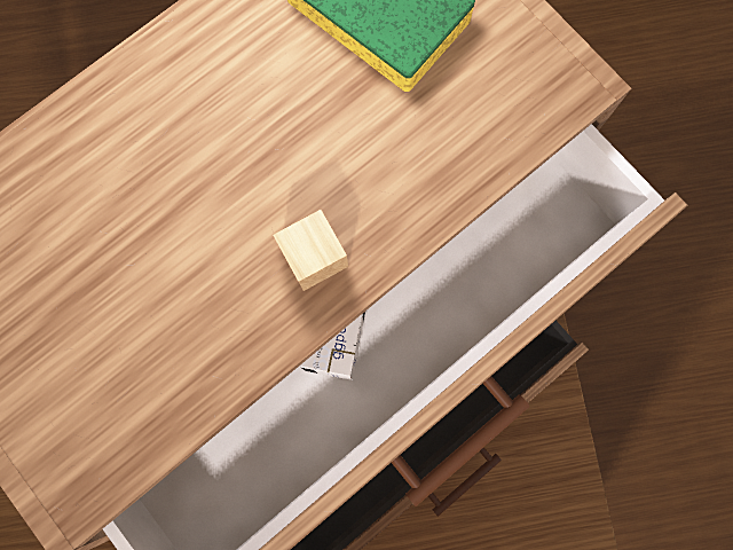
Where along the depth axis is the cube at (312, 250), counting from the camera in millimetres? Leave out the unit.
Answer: 431
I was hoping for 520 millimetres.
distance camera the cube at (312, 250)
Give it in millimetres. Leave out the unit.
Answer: 431
